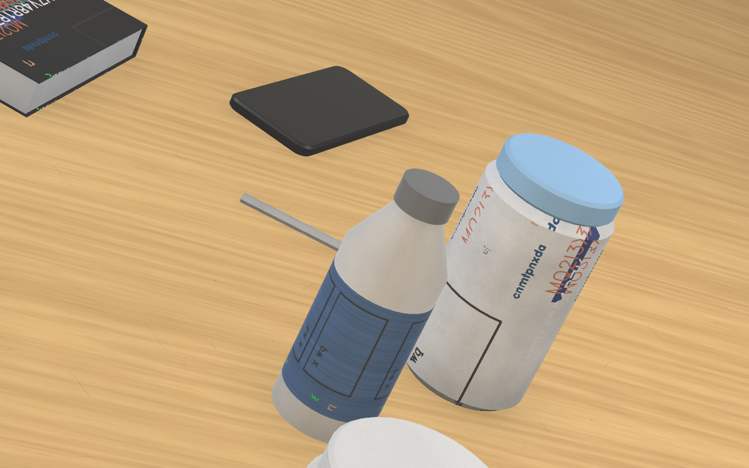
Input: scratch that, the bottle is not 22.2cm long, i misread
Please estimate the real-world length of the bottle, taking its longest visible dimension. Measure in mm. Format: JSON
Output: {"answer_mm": 150}
